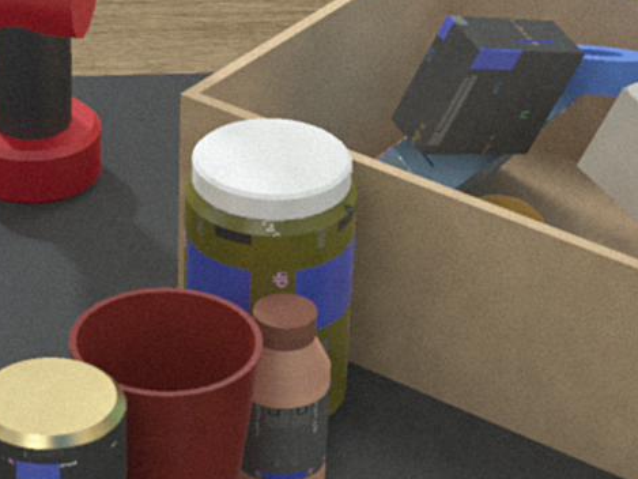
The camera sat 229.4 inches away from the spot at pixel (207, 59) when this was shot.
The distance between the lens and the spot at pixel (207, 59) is 229.4 inches.
